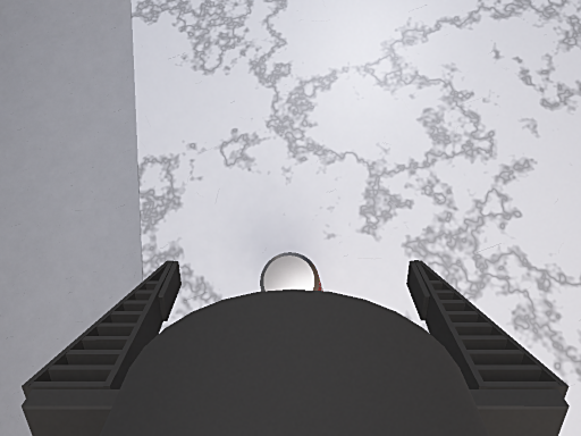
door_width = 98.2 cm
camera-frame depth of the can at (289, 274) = 39.8 cm.
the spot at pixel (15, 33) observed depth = 182.7 cm.
